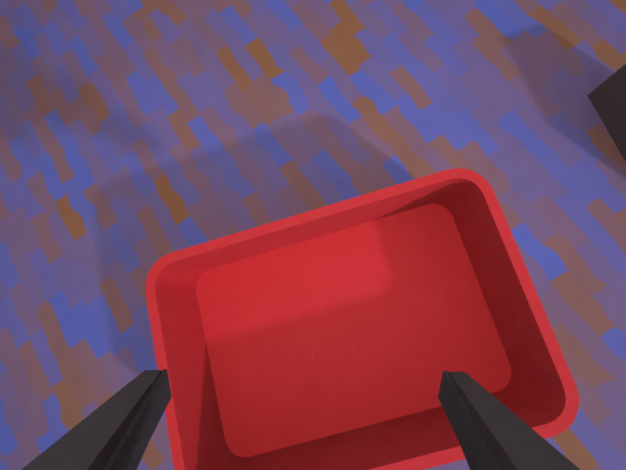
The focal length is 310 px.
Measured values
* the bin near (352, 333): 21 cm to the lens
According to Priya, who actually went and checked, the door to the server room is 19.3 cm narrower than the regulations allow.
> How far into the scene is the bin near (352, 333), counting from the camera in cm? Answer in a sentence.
In camera coordinates, the bin near (352, 333) has a depth of 21 cm.
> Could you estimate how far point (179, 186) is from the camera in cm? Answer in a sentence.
The range from the camera to point (179, 186) is 24.7 cm.
